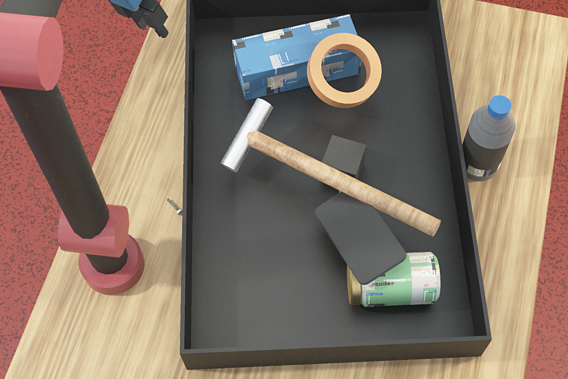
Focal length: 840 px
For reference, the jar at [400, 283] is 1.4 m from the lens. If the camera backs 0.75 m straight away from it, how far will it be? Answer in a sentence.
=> It works out to 2.15 m.
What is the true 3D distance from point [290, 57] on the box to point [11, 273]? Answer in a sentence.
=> From point [290, 57] on the box to point [11, 273] it is 1.473 m.
